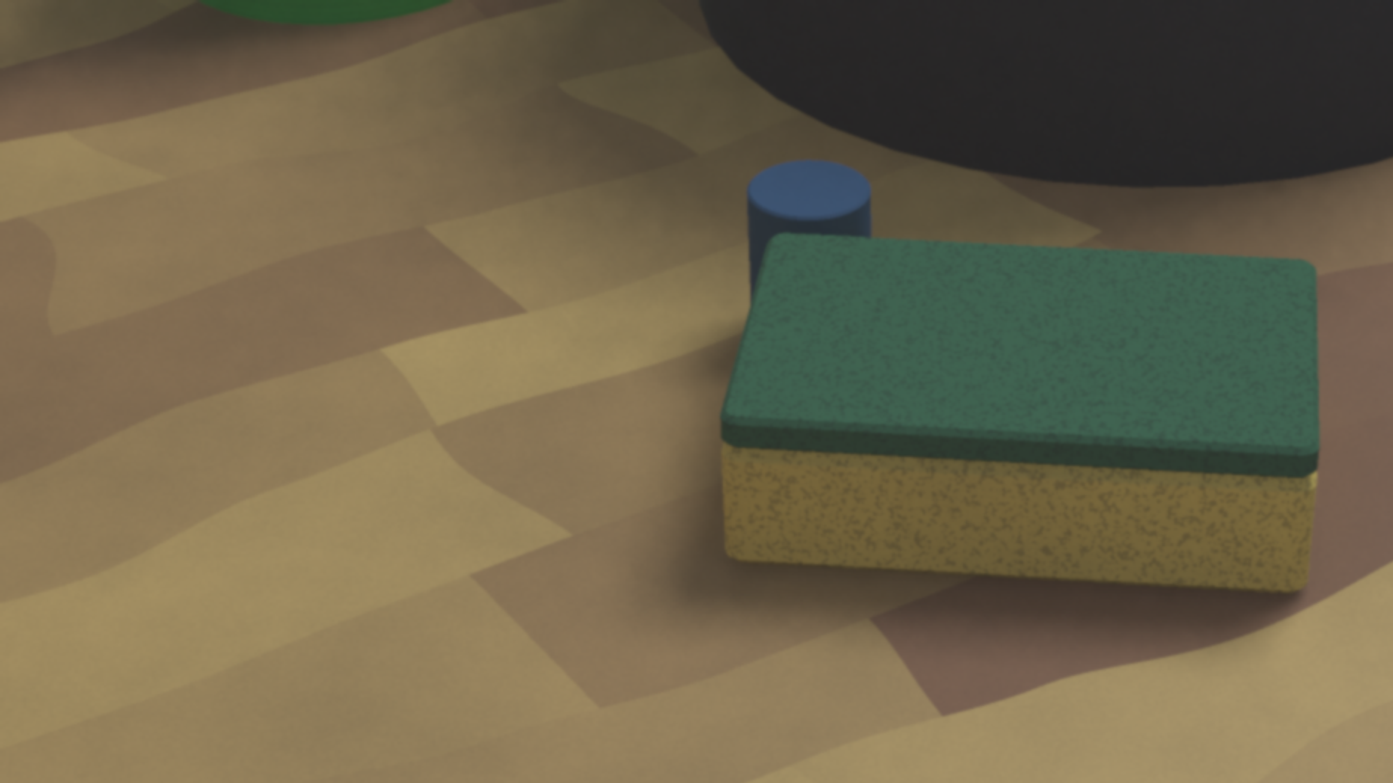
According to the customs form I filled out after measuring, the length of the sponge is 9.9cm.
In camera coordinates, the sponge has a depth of 52.1cm.
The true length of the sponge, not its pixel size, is 9.9cm.
